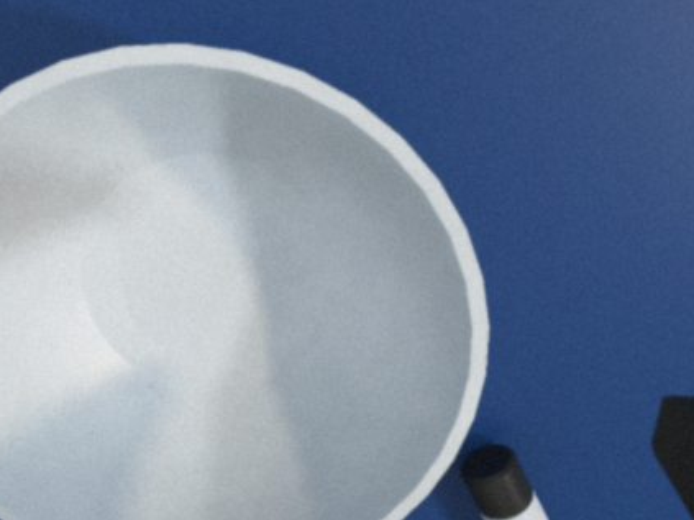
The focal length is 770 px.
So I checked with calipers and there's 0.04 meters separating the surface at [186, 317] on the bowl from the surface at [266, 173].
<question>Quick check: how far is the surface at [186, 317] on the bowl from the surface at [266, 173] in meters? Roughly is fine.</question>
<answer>0.04</answer>
